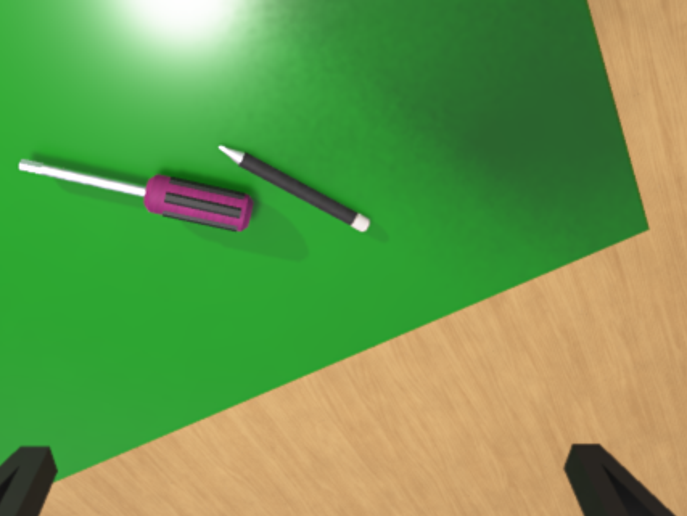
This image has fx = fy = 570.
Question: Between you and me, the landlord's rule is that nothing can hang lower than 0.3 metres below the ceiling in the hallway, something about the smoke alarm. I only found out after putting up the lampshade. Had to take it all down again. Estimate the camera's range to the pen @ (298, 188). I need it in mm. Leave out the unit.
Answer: 278

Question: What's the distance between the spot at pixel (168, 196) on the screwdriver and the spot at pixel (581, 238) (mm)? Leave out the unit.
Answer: 219

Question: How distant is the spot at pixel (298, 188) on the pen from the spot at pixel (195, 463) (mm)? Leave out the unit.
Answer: 1439

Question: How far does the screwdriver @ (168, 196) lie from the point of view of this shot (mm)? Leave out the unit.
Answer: 262

